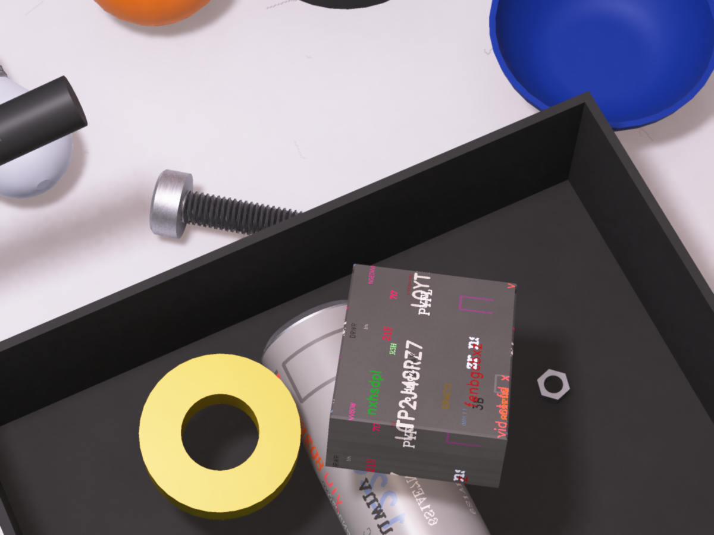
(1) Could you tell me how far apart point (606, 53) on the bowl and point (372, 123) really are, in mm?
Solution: The 3D distance between point (606, 53) on the bowl and point (372, 123) comes to 118 millimeters.
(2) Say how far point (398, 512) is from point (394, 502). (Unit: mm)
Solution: The straight-line distance between point (398, 512) and point (394, 502) is 5 millimeters.
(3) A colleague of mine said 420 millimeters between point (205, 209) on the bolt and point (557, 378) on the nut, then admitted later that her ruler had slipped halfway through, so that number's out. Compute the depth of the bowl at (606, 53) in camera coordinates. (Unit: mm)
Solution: The camera is separated from the bowl at (606, 53) by 902 millimeters.
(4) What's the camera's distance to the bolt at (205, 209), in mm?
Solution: Along the camera's viewing axis, the bolt at (205, 209) is 848 millimeters out.
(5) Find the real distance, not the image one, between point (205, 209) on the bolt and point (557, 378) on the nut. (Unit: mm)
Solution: A straight line from point (205, 209) on the bolt to point (557, 378) on the nut would be 175 millimeters long.
